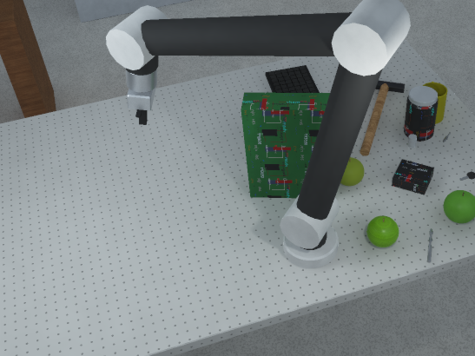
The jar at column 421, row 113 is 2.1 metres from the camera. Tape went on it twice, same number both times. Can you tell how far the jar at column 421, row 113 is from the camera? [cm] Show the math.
Distance from the camera ≈ 210.0 cm (from the question)
No estimate is needed, so the answer is 210.0 cm.
